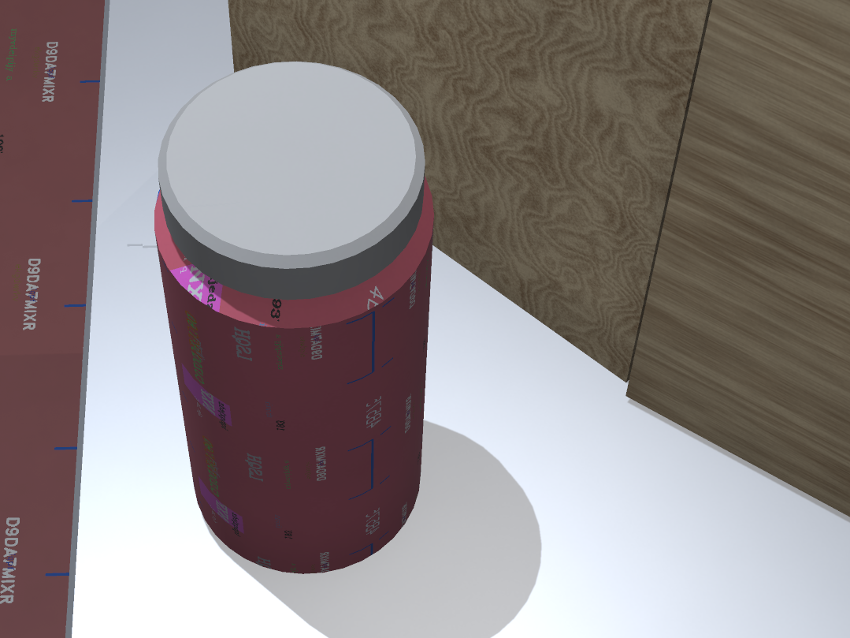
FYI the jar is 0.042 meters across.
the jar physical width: 0.042 meters
